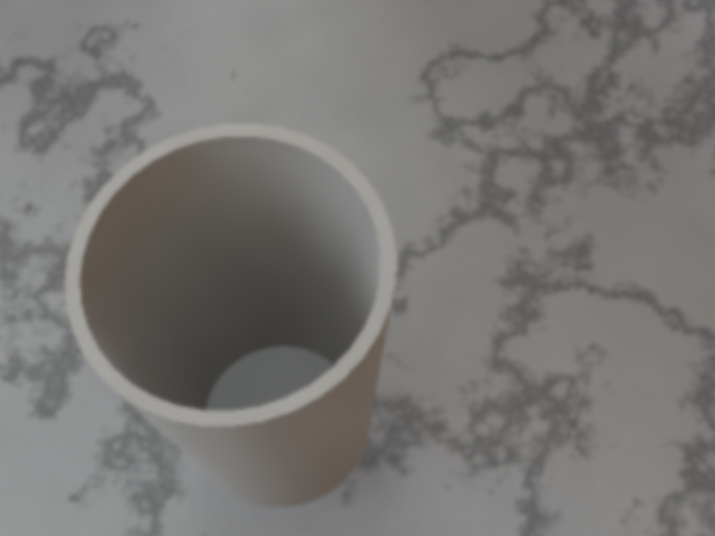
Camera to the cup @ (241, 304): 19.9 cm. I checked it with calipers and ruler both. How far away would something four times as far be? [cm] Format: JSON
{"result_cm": 79.6}

